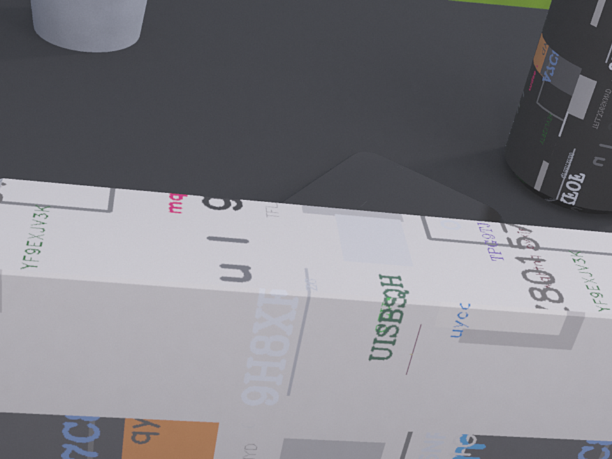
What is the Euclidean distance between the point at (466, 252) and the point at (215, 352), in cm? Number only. 6.8
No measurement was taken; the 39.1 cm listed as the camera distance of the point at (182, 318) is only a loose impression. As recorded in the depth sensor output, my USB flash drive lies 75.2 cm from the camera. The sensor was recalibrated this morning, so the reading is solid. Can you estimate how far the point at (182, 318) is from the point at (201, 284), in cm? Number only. 1
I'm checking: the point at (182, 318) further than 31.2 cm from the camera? no
